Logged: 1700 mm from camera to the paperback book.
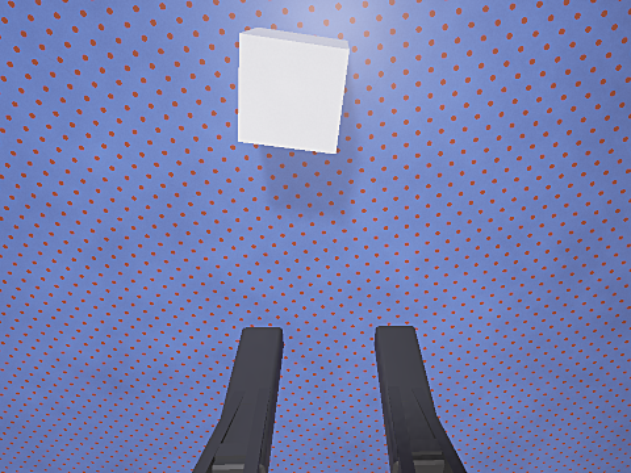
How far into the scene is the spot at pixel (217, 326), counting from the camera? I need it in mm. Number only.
282
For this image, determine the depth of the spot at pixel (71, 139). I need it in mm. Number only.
225
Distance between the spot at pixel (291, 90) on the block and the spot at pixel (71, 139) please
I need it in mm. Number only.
128
